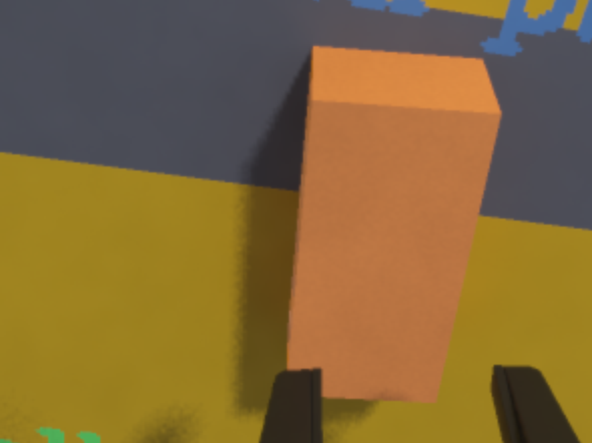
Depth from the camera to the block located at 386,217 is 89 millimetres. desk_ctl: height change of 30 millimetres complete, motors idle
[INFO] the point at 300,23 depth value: 89 millimetres
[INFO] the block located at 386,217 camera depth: 89 millimetres
